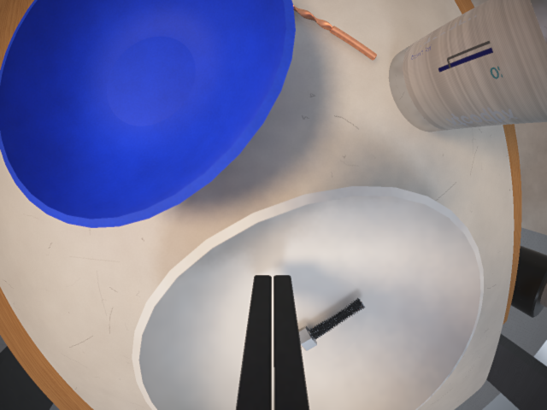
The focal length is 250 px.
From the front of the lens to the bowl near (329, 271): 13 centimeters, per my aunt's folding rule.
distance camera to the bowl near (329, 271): 13 centimeters
